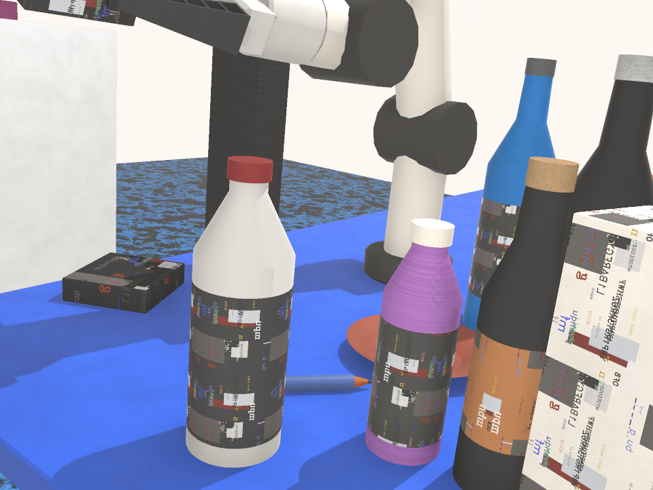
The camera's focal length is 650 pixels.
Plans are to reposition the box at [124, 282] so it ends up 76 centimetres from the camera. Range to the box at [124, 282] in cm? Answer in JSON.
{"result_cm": 71}
